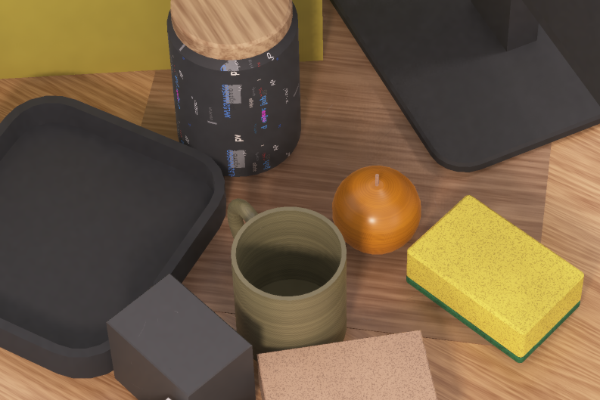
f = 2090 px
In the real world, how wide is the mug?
Around 7 centimeters.
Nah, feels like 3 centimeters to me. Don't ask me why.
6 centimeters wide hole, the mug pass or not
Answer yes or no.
No.
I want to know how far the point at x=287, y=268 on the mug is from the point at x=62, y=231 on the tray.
Around 16 centimeters.
